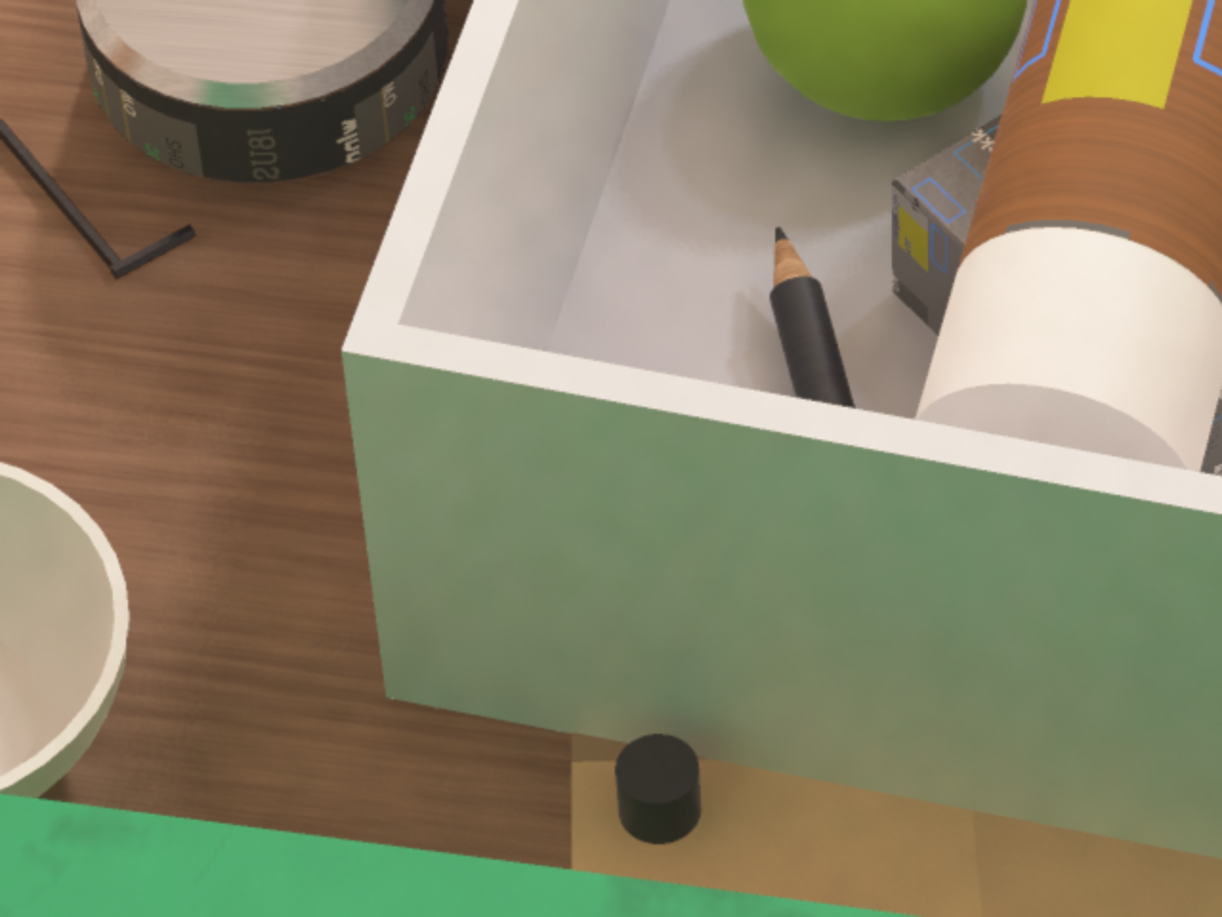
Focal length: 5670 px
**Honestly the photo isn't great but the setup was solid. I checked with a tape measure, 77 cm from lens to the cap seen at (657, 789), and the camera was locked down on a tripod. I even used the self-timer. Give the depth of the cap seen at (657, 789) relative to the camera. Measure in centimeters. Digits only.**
77

